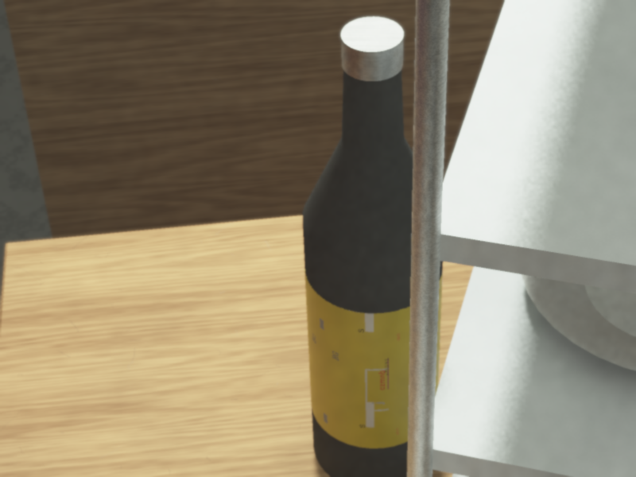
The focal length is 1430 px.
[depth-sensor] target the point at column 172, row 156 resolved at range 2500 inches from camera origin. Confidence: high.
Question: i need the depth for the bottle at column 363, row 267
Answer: 29 inches.

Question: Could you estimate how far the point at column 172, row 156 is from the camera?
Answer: It looks closer to 53.1 inches, so I'd double-check that 2500 inches.

